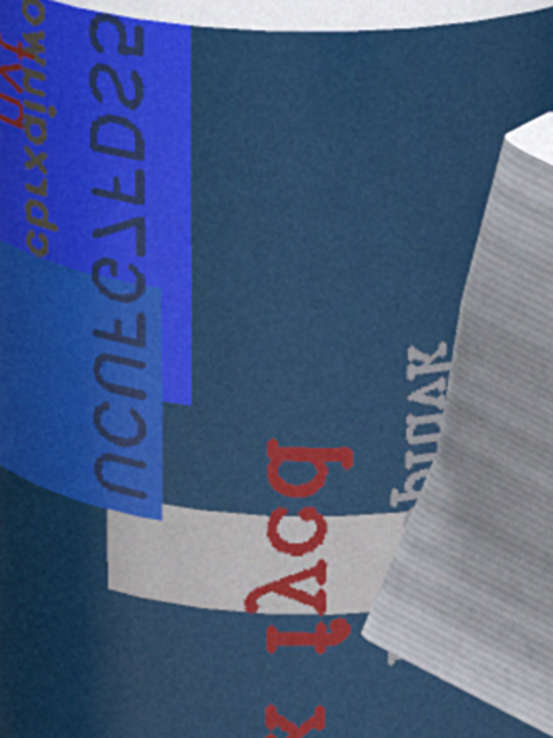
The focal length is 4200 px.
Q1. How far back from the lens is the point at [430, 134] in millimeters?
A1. Maybe 403 mm.

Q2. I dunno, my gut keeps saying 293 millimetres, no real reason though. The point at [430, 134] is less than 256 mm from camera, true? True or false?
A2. False

